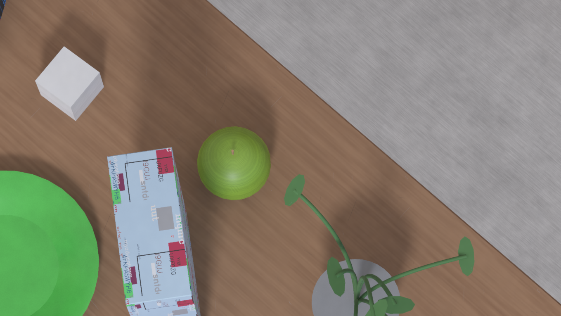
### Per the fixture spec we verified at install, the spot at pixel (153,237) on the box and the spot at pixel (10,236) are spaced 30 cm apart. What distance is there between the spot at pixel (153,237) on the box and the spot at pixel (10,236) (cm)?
30 cm

